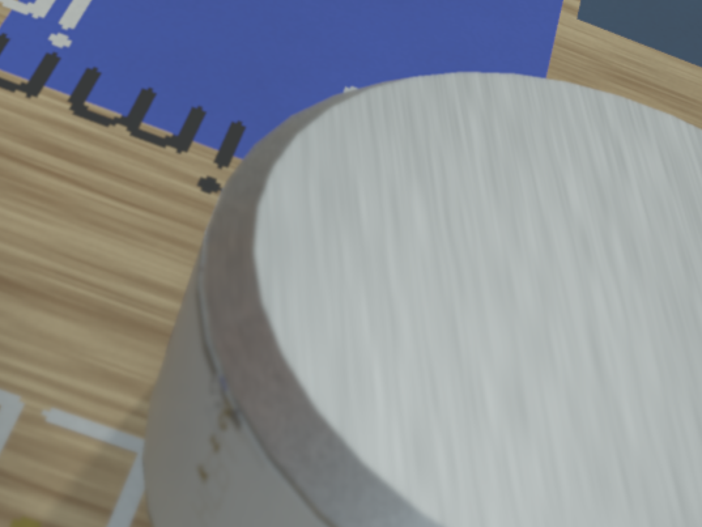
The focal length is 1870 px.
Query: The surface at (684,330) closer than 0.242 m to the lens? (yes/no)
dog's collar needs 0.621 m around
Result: yes
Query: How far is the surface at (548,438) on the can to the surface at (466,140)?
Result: Around 0.043 m, point to point.
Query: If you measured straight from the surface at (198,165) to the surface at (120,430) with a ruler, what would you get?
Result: Roughly 0.048 m in a straight line.
